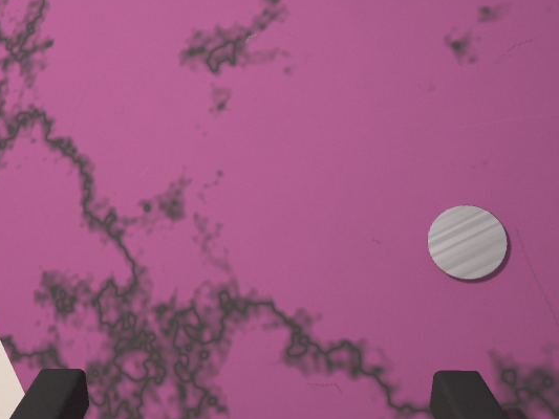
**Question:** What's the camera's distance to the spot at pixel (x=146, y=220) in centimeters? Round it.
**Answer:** About 16 centimetres.

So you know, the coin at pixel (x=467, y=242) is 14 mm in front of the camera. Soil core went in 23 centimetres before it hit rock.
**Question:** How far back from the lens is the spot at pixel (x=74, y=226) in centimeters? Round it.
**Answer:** Close to 17 centimetres.

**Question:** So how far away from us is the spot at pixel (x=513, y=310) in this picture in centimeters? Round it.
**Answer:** I'd say 13 centimetres.

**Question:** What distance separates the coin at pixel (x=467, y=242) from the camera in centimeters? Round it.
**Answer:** I think there's been a mix-up: it looks like 14 centimetres, not 14 mm.

